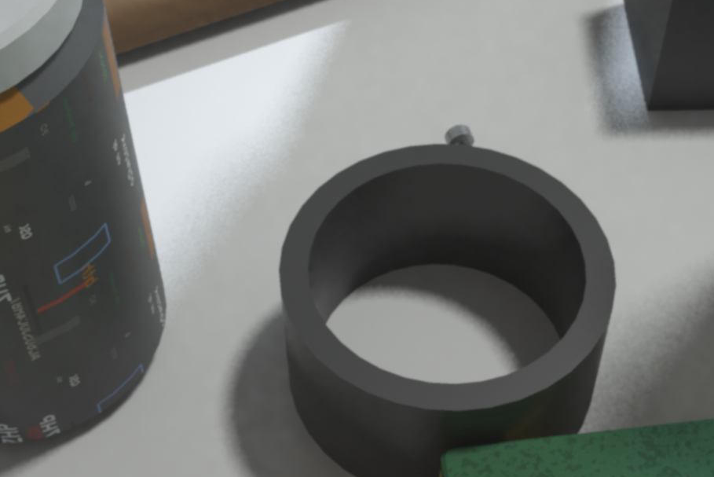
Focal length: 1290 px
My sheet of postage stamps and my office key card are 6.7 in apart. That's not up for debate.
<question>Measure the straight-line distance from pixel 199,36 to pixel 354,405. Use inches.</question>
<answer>7.8</answer>
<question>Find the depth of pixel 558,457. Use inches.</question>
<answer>13.1</answer>
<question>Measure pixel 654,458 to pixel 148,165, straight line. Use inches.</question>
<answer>8</answer>
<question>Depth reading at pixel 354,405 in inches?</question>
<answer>13.3</answer>
